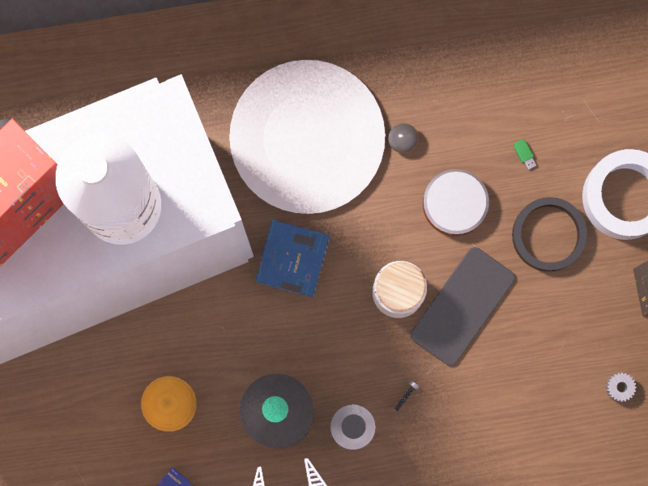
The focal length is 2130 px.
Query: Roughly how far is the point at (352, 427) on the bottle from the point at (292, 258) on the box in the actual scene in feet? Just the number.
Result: 0.9
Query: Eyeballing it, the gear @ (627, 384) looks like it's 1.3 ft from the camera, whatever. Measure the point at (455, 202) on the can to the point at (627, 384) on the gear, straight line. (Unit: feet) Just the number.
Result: 1.1
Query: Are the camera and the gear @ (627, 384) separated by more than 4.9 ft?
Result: yes
